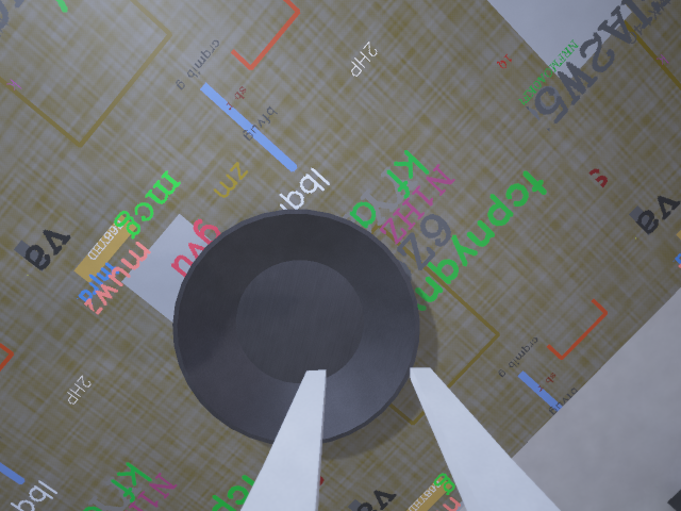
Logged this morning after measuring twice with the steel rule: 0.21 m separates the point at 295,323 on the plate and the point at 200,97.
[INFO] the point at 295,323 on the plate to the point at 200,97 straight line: 0.21 m
